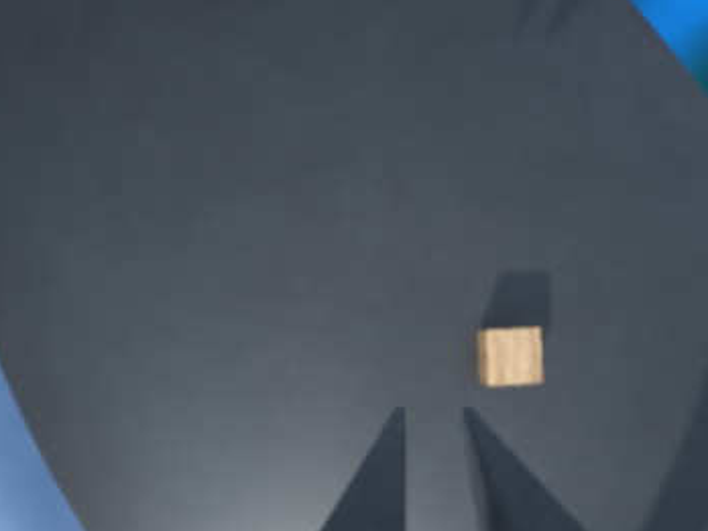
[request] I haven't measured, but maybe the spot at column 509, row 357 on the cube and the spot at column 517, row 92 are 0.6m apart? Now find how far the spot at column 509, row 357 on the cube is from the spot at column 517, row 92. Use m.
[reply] About 0.196m
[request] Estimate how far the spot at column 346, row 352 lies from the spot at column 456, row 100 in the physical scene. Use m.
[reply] About 0.197m
